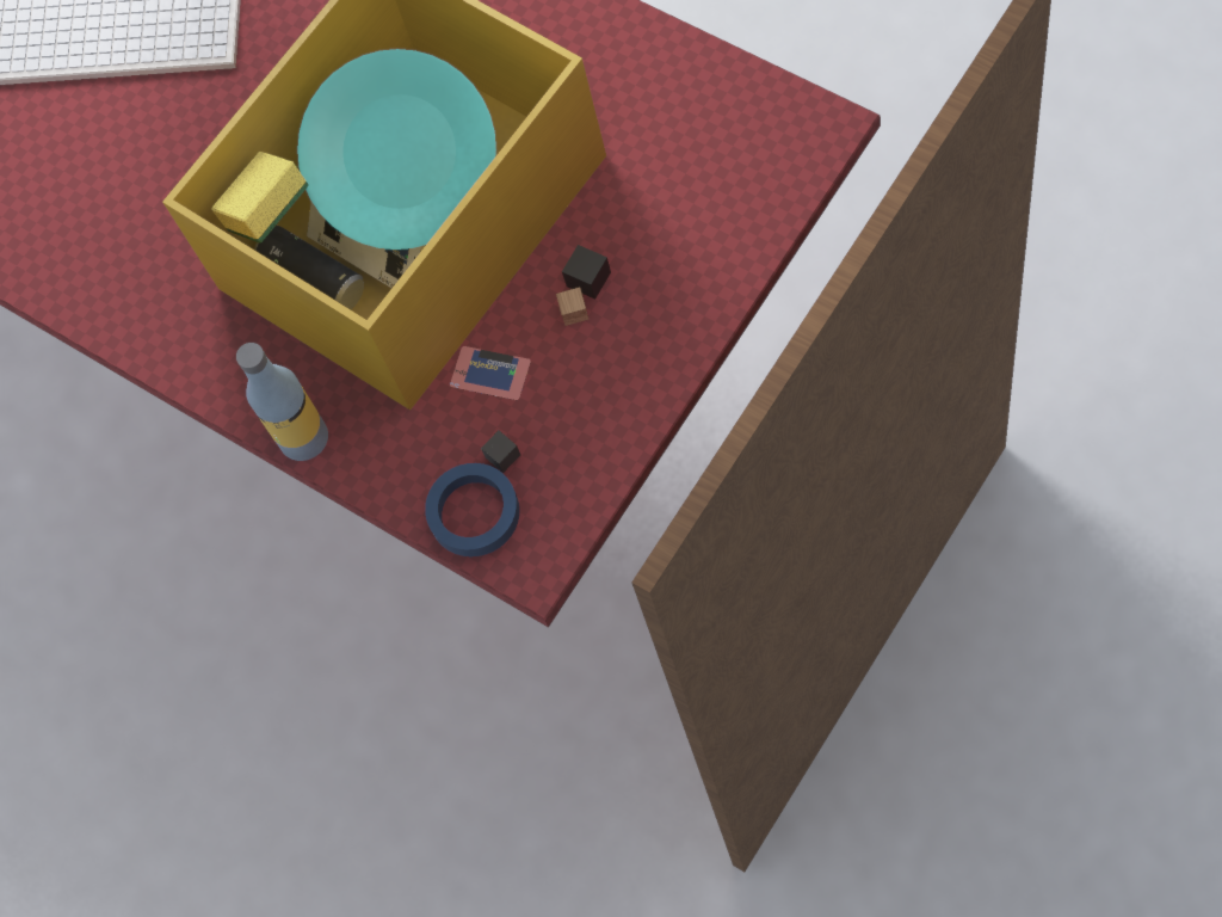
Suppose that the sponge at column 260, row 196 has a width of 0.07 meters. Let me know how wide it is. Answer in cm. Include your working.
Physical size = 7.0 cm (given)
So the width is 7.0 cm.
